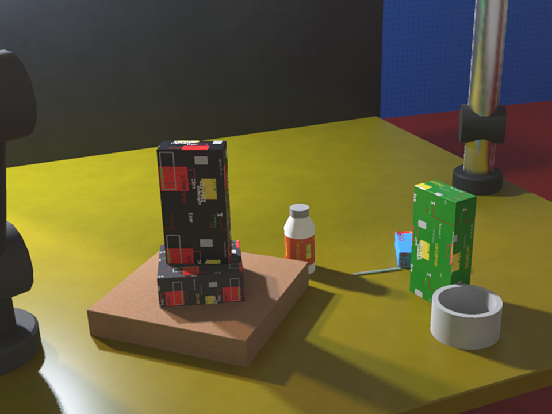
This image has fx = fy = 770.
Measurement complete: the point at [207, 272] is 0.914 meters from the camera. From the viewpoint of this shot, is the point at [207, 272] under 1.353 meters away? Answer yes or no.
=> yes
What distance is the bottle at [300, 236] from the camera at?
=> 1.037 meters
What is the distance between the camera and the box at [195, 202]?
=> 0.904 meters
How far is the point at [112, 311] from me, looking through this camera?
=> 0.91 meters
